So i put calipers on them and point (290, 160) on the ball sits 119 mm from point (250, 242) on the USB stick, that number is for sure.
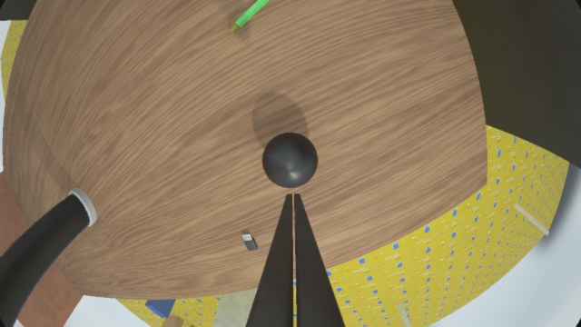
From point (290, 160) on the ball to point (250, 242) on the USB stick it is 119 mm.
